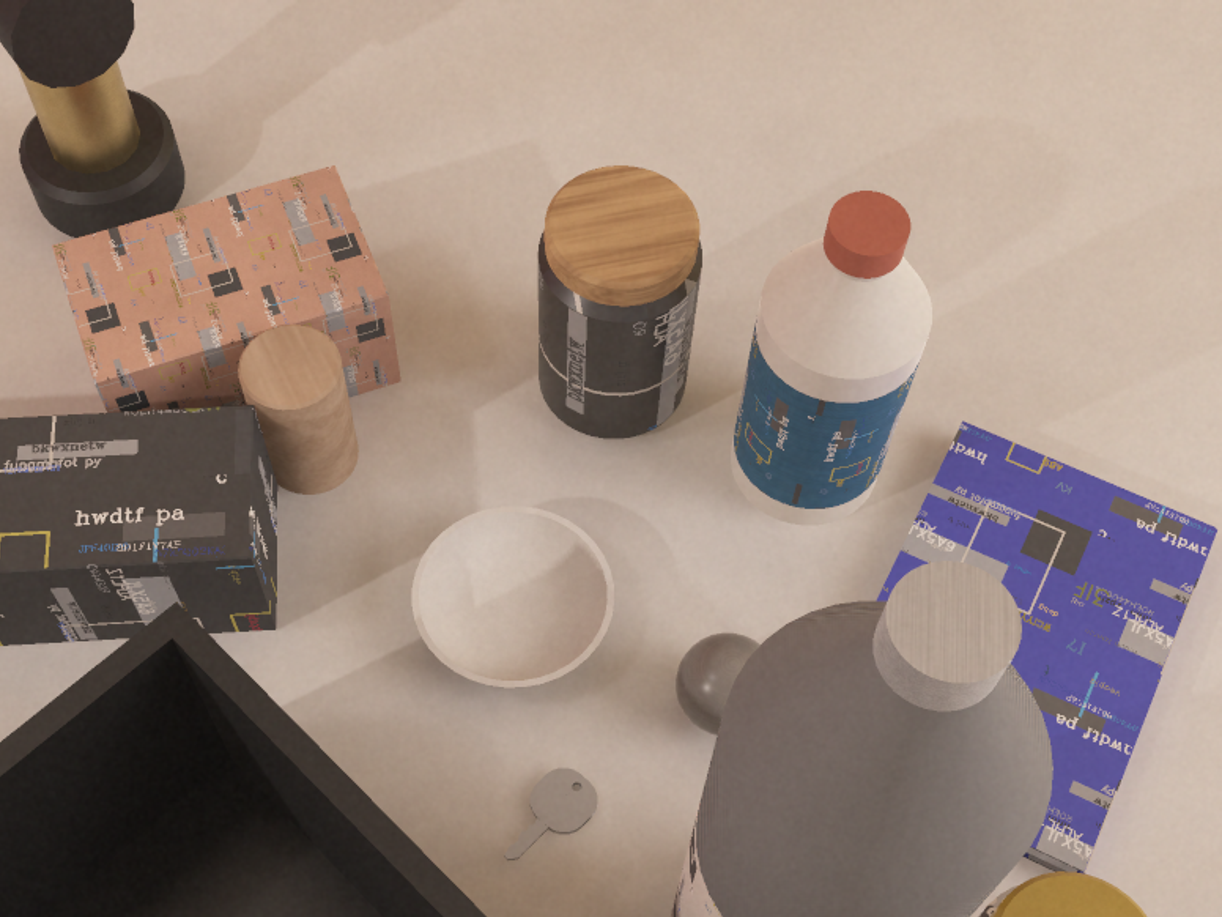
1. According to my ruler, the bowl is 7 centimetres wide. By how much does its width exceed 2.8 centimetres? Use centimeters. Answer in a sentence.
That would be 4.2 centimetres.
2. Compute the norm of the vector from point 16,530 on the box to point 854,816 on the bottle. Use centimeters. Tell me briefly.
Straight line: 31.9 centimetres.
